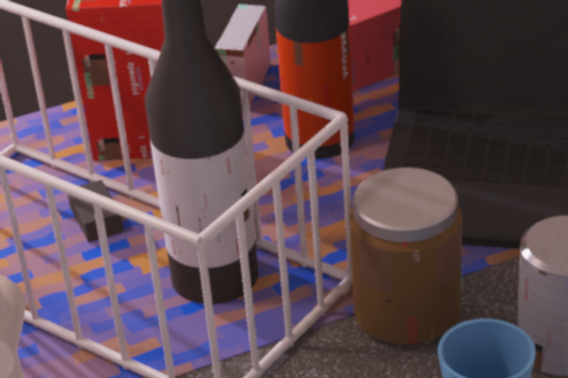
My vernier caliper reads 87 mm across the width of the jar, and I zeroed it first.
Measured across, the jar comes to 87 mm.
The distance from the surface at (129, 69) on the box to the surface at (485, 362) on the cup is 463 mm.
